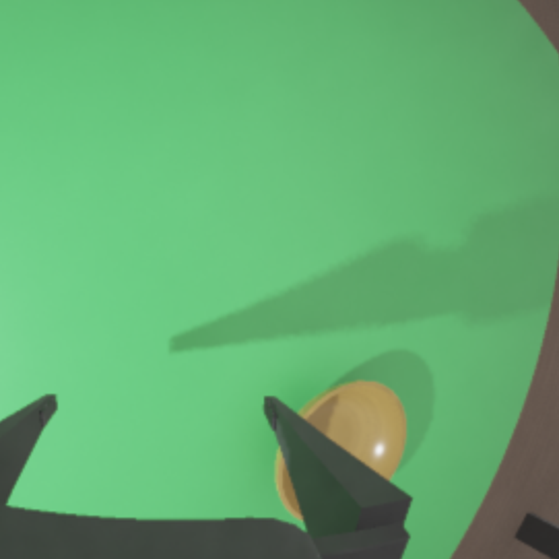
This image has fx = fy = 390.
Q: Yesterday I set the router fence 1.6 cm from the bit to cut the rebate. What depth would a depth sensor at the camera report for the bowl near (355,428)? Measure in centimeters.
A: 26 cm.
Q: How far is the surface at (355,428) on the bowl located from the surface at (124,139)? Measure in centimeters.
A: 23 cm.
